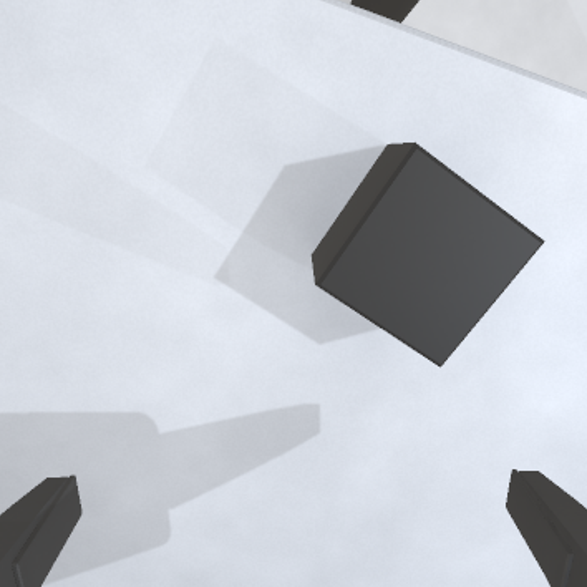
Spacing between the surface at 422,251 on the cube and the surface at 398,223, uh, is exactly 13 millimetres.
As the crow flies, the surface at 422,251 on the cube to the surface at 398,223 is 13 millimetres.
